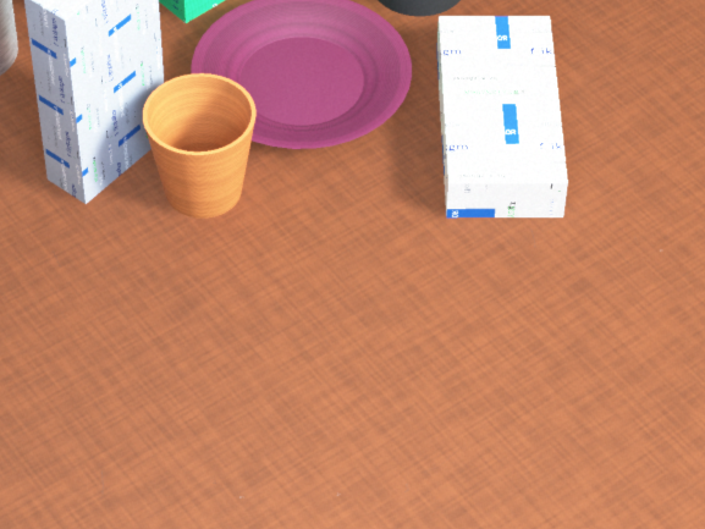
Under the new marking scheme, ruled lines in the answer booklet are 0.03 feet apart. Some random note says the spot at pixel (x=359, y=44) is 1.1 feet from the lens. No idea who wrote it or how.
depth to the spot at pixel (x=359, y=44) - 5.7 feet
